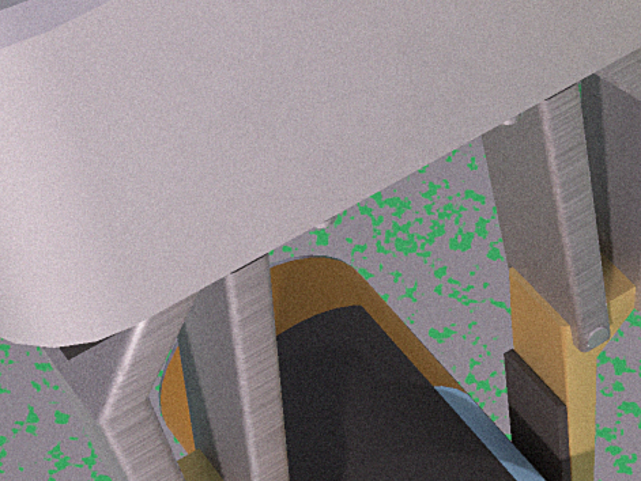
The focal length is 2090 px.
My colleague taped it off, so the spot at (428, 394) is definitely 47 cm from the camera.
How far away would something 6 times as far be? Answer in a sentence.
It works out to 282 cm.

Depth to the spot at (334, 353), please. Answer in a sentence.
The range from the camera to the spot at (334, 353) is 48 cm.

